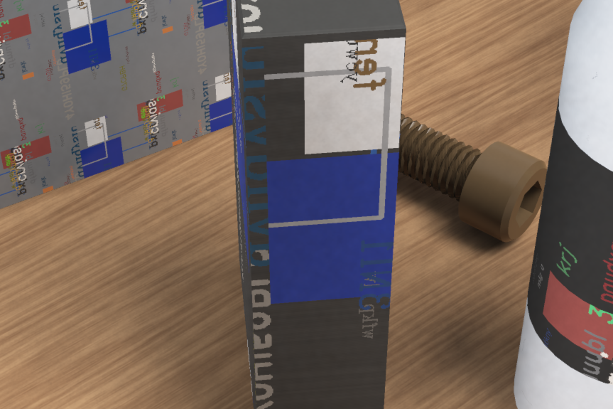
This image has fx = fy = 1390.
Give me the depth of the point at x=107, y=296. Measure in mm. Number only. 469
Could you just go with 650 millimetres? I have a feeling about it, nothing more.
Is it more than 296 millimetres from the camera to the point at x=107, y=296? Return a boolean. True
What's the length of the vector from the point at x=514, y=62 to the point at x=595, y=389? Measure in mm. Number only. 201
